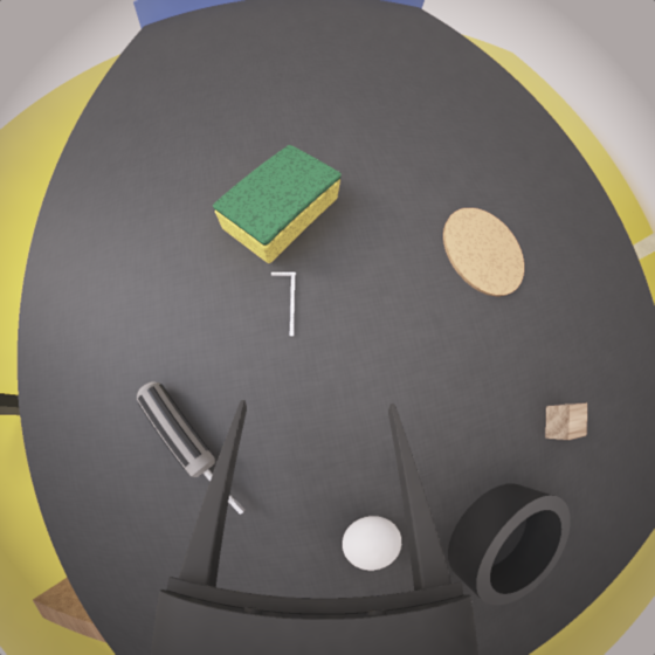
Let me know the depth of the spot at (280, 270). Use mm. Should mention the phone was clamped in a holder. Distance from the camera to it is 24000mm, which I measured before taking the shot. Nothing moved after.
That 24000mm doesn't fit this picture. I'd estimate 215mm.
